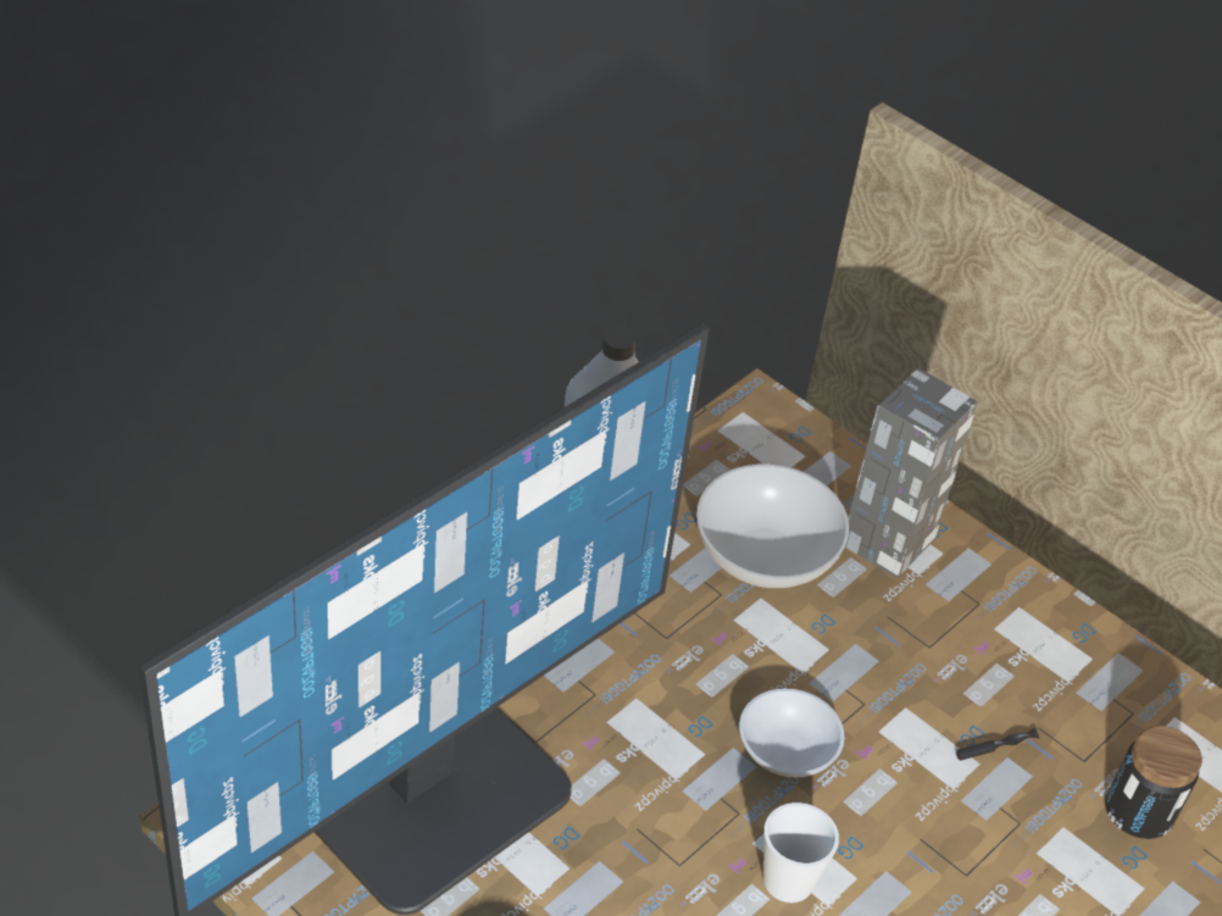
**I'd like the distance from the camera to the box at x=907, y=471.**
6.6 feet

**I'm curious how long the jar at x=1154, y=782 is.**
0.4 feet

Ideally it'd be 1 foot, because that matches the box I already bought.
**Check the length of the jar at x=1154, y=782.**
0.4 feet

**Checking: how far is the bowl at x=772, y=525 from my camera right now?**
7.1 feet

